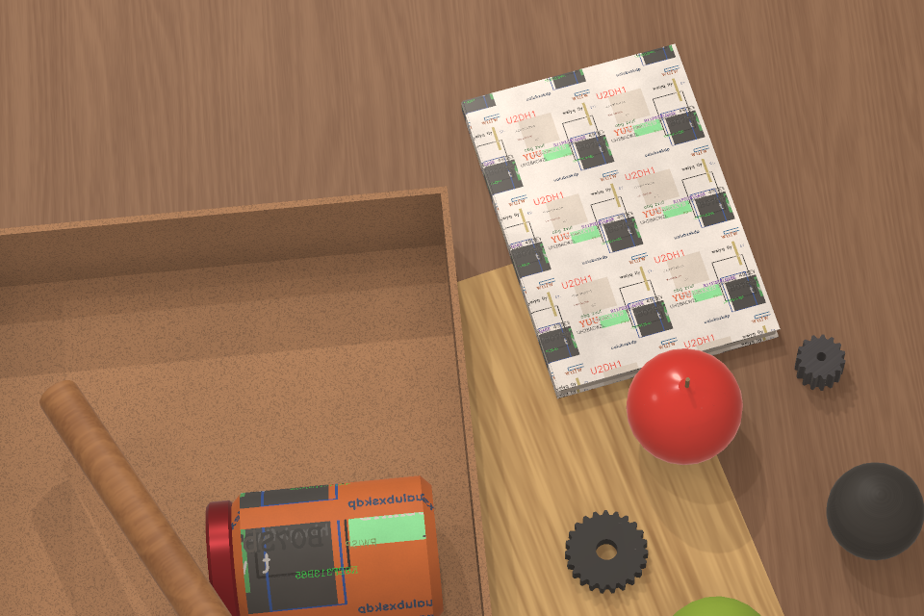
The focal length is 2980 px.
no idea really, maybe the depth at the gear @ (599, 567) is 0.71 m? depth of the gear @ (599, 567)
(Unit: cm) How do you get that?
Real span ≈ 4.8 cm
Opposite edges: (565, 551), (648, 551)
Span in the image = 648 - 565 = 83 px
Distance from the camera = focal length × real span / span in the image = 2980 × 4.8 / 83 = 172.3 cm
